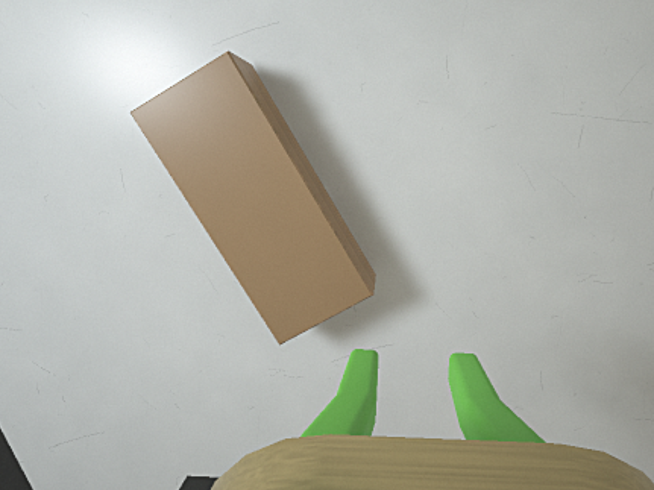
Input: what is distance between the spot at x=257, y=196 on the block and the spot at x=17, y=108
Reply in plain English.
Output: The Euclidean distance from the spot at x=257, y=196 on the block to the spot at x=17, y=108 measures 16.3 centimetres.
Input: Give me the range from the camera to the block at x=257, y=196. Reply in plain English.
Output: The camera is separated from the block at x=257, y=196 by 20 centimetres.
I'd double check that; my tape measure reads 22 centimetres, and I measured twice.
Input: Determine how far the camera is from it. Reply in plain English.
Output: The block at x=257, y=196 is at a depth of 22 centimetres.
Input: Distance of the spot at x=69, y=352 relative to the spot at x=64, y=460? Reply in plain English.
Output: The 3D distance between the spot at x=64, y=460 and the spot at x=69, y=352 comes to 8.8 centimetres.
